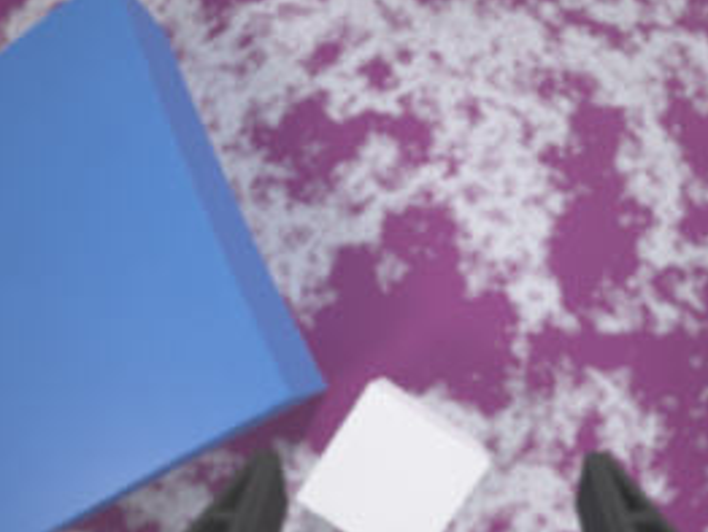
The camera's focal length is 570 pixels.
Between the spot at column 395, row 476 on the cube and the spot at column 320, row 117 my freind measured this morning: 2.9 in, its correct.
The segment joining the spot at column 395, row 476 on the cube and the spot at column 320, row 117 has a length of 2.9 in.
